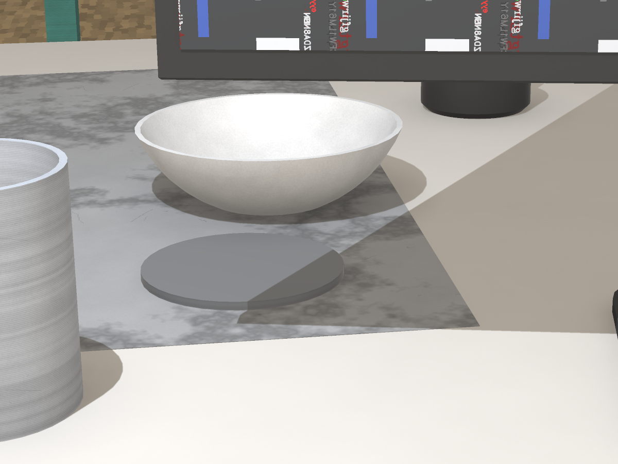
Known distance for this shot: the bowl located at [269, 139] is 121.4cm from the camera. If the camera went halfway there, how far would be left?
Going by the figure you gave, it's 60.7cm.
